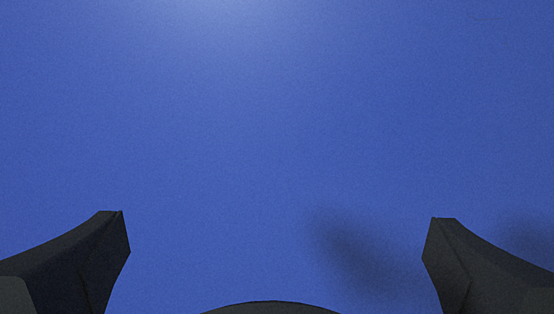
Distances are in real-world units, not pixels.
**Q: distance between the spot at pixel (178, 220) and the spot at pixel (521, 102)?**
197 mm

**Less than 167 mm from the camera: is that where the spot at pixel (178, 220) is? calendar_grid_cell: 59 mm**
no

